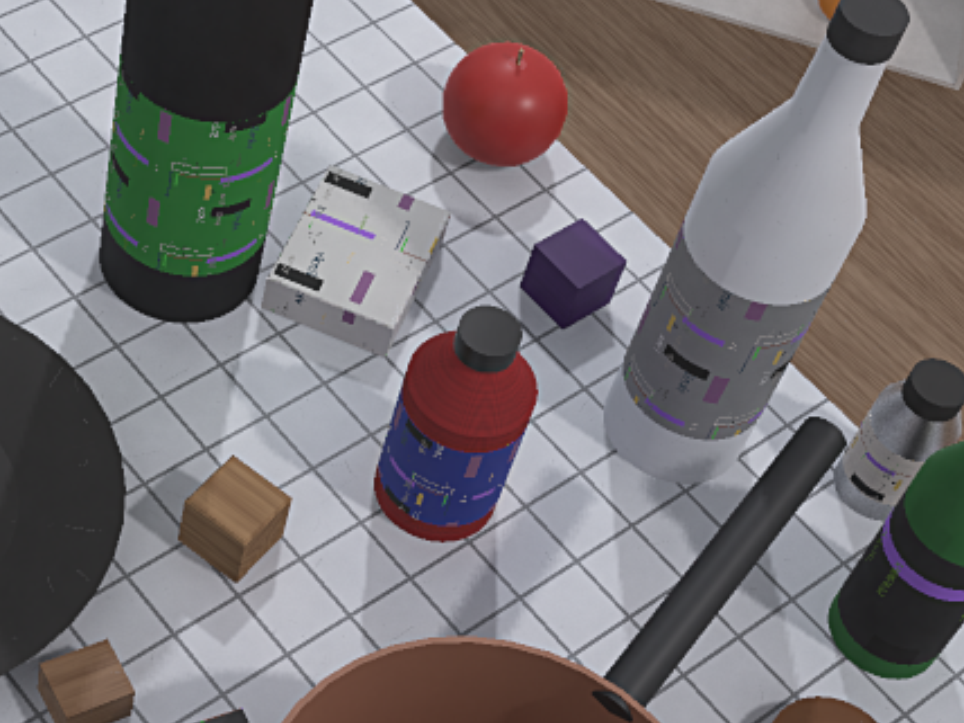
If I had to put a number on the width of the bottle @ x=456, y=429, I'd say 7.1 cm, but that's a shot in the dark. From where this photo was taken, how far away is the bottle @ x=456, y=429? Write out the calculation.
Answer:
Actual span ≈ 6.1 cm
Endpoints: (398, 402), (520, 443)
Span in the image = √((520 − 398)² + (443 − 402)²) = 129 px
Focal length ≈ 2160 px
Depth = focal length × actual span / span in the image = 2160 × 6.1 / 129 = 102.1 cm
